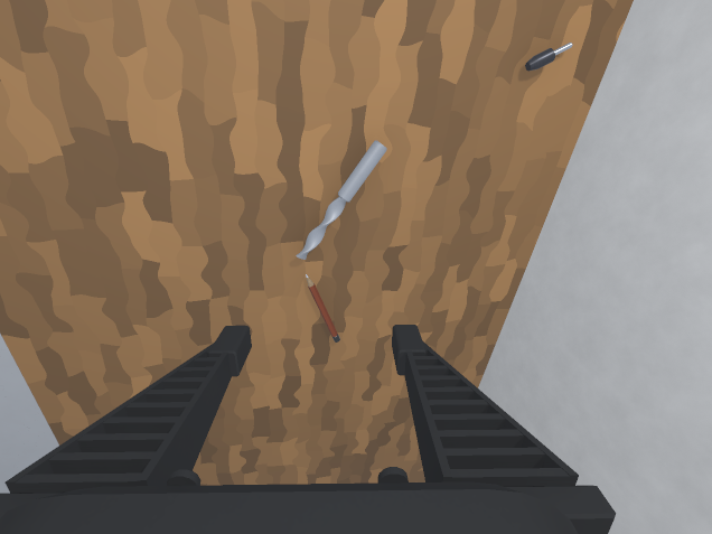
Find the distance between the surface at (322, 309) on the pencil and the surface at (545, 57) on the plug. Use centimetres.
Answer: About 29.1 cm
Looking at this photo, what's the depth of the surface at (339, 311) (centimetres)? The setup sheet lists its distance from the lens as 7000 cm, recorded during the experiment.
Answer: 7000 cm can't be right. It looks like about 37.2 cm.
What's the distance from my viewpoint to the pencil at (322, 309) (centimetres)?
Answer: About 35.7 cm
